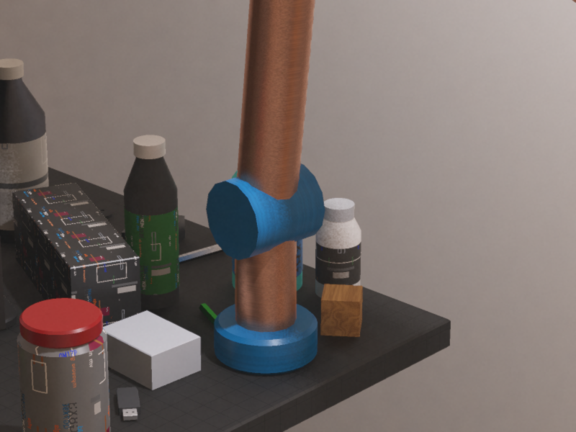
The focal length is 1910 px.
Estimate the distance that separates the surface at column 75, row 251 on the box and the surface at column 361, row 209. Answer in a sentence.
The Euclidean distance from the surface at column 75, row 251 on the box to the surface at column 361, row 209 measures 50 cm.
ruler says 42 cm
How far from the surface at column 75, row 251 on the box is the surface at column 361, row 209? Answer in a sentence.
Taking depth into account, the surface at column 75, row 251 on the box and the surface at column 361, row 209 are 42 cm apart.
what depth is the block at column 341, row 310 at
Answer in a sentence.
Measured from the camera, the block at column 341, row 310 is 148 cm away.
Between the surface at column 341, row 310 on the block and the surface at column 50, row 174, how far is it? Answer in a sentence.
Measured in 3D, the distance from the surface at column 341, row 310 on the block to the surface at column 50, row 174 is 44 cm.
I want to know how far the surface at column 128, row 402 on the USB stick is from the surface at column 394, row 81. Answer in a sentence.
The straight-line distance between the surface at column 128, row 402 on the USB stick and the surface at column 394, row 81 is 51 cm.
